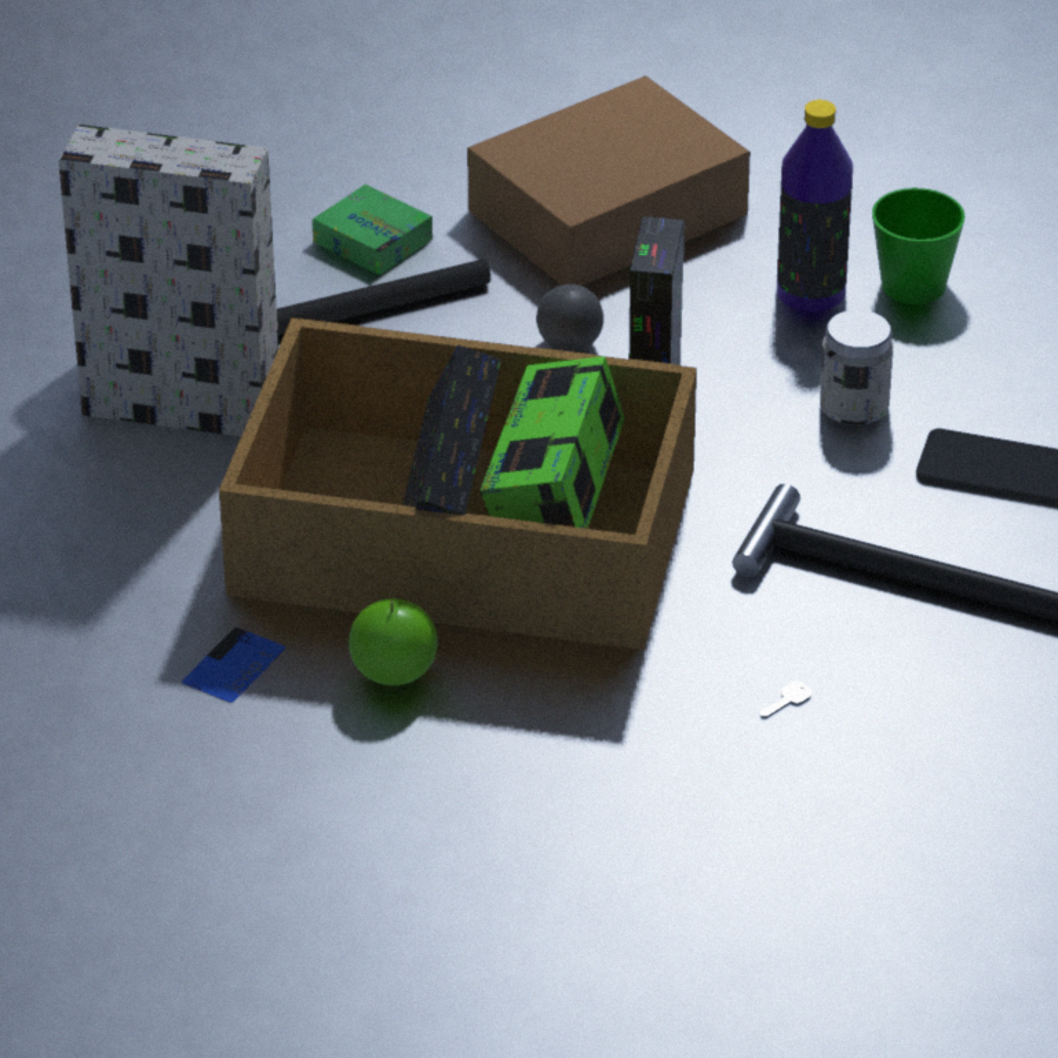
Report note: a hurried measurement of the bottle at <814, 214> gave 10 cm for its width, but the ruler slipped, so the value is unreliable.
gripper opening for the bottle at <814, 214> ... 7 cm.
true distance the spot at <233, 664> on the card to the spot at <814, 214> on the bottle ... 76 cm.
